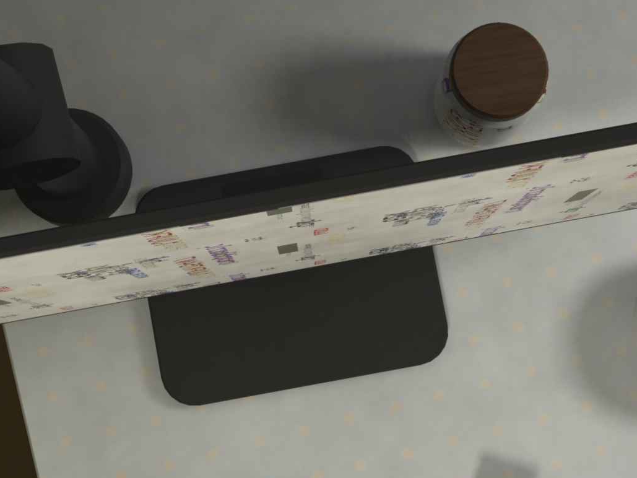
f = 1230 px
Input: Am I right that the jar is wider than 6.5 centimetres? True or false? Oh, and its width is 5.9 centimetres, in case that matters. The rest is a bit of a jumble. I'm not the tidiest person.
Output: False.
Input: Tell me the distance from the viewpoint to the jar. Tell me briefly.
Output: It's 68.3 centimetres away.
